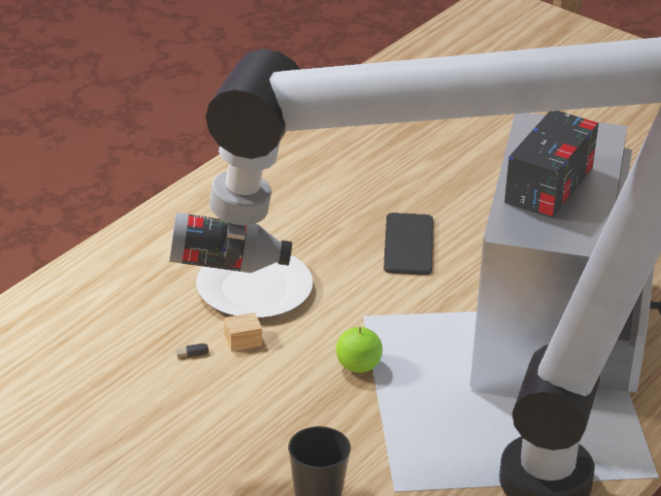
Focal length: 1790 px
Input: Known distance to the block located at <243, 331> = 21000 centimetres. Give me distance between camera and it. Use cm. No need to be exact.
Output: It looks closer to 240 centimetres, so I'd double-check that 21000 centimetres.
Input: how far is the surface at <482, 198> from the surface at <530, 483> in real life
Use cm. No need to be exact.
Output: 67 centimetres
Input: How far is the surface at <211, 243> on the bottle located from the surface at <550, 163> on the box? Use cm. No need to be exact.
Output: 44 centimetres
